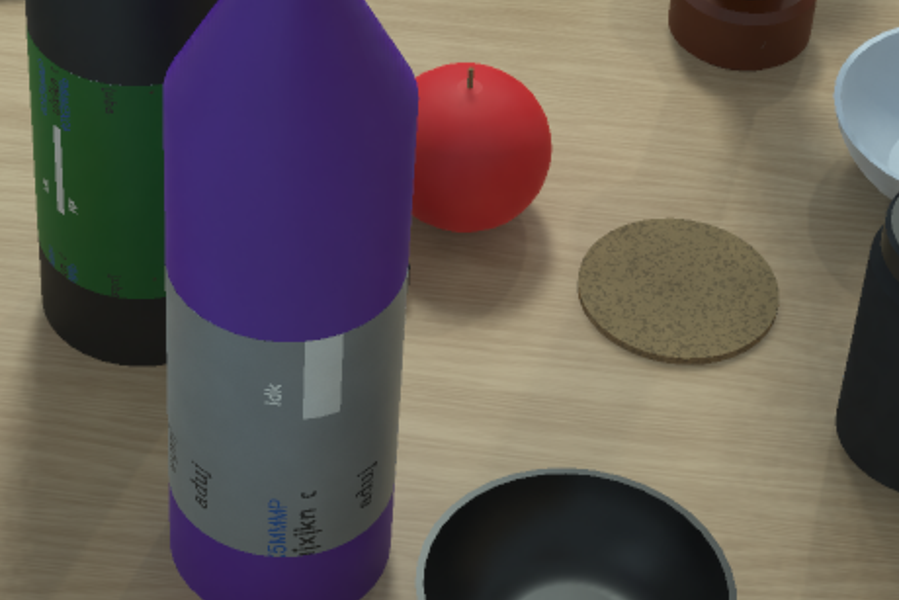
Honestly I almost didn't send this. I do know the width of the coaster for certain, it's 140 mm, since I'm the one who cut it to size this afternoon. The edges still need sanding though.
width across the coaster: 140 mm
